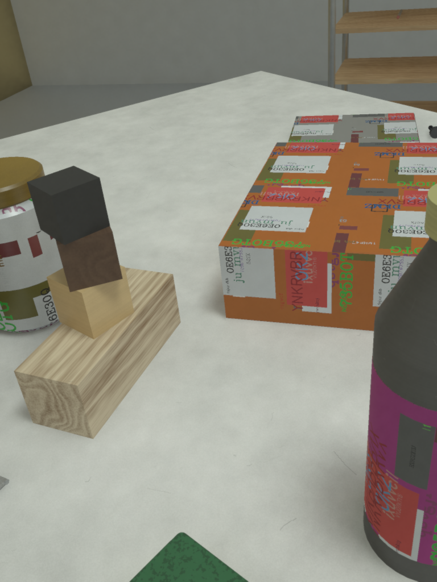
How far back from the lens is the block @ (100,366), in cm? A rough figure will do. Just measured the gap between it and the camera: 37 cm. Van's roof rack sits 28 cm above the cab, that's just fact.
37 cm
